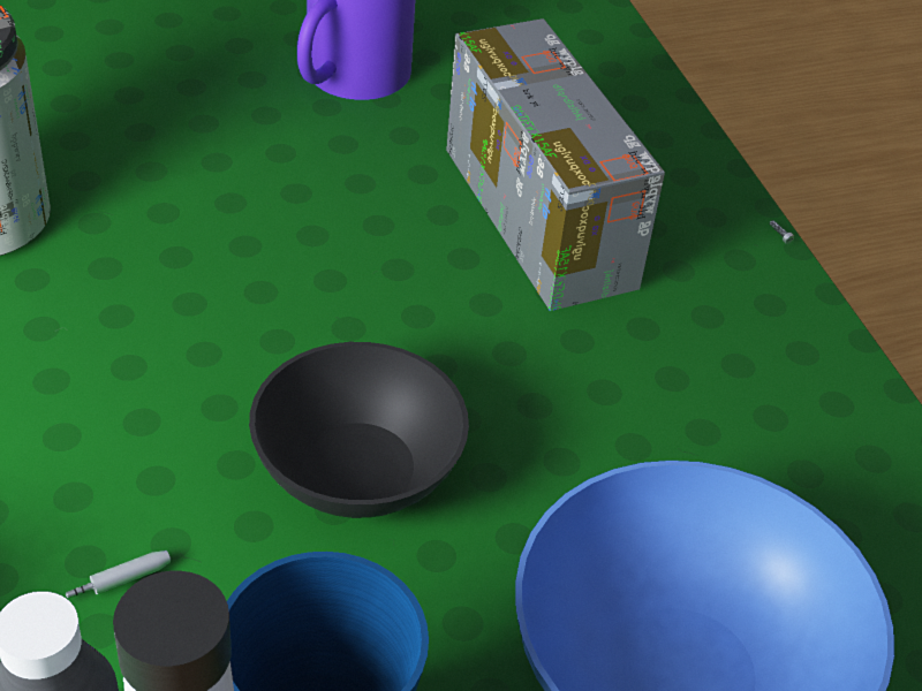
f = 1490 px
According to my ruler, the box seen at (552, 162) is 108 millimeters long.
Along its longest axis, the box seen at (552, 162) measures 108 millimeters.
